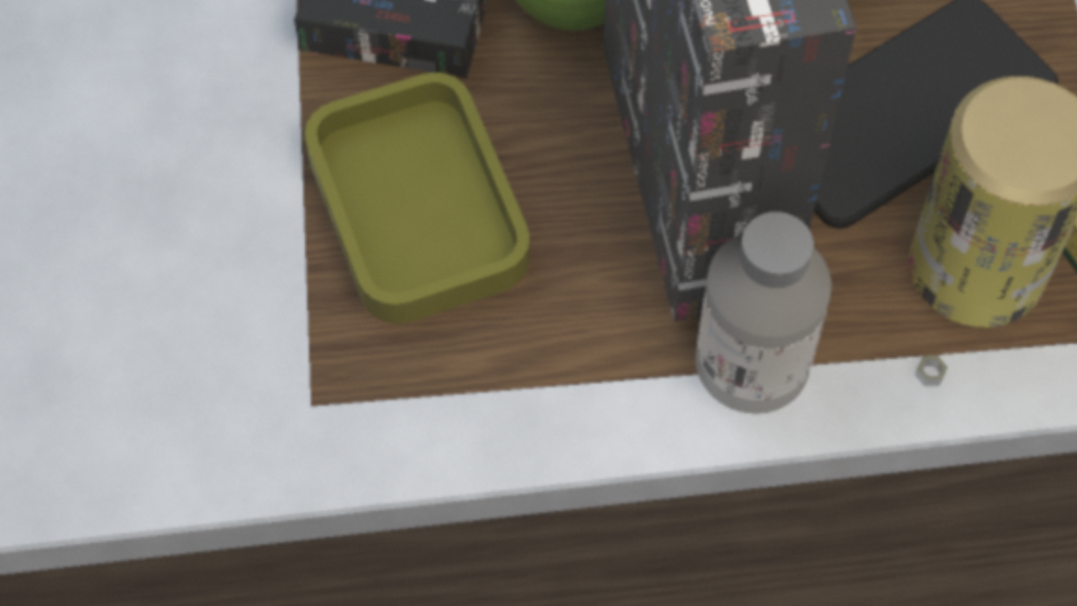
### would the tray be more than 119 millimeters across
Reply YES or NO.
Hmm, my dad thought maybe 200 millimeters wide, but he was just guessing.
NO

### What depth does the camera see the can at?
843 millimeters

